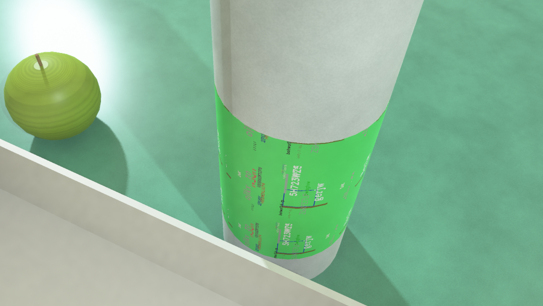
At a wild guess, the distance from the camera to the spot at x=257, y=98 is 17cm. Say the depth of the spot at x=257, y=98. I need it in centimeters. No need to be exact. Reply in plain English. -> The scene depth at the spot at x=257, y=98 is 20cm.
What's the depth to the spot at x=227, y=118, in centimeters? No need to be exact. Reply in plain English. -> Seen from the camera, the spot at x=227, y=118 lies at a depth of 23cm.
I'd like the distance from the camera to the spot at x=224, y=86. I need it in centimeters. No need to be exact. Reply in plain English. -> The depth of the spot at x=224, y=86 is 22cm.
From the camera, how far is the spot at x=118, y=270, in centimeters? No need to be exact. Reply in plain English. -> The range from the camera to the spot at x=118, y=270 is 33cm.
